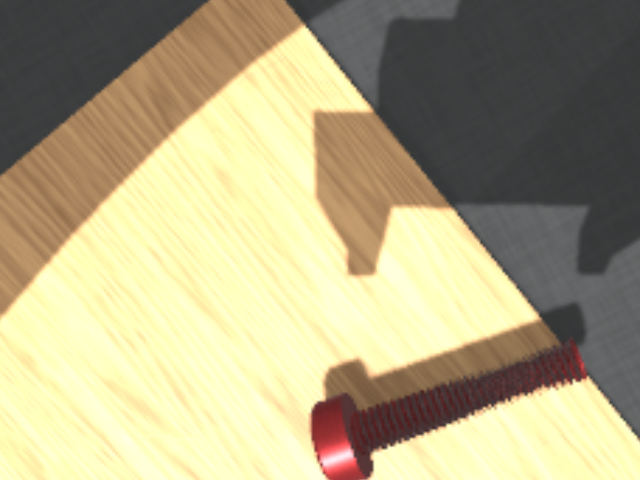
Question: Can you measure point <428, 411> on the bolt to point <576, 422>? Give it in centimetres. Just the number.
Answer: 6

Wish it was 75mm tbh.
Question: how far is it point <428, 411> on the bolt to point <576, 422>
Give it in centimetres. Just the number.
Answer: 6

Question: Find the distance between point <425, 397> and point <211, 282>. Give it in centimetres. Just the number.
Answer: 8.8

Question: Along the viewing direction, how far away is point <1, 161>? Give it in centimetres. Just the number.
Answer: 26.9

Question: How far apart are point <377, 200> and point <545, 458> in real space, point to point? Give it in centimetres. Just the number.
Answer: 11.5

